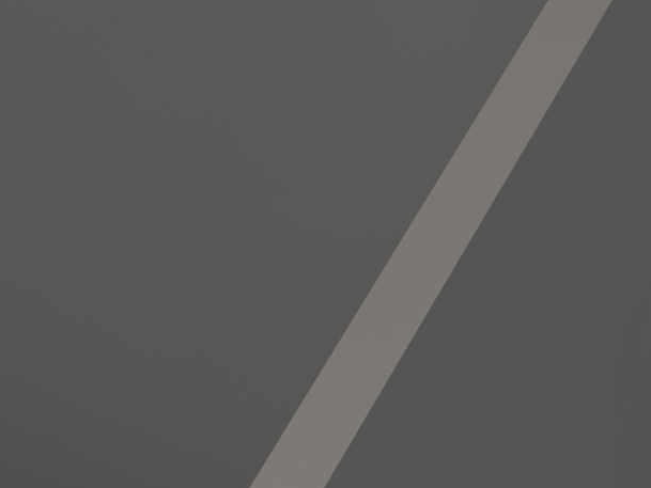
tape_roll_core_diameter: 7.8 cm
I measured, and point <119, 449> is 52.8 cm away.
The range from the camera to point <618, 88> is 36.7 cm.
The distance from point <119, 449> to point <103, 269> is 3.2 cm.
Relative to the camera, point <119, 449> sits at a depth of 52.8 cm.
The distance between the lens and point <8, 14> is 48.7 cm.
